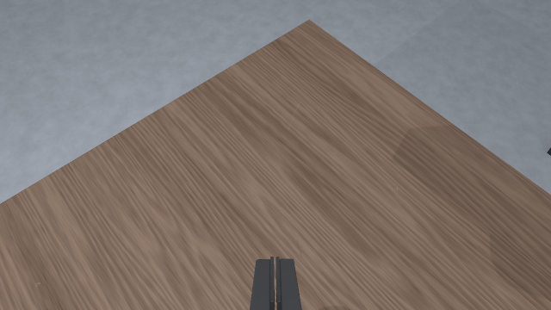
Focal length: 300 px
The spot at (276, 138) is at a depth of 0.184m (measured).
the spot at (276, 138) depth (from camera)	0.184m
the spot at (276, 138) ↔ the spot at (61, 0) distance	1.757m
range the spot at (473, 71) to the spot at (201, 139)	1.48m
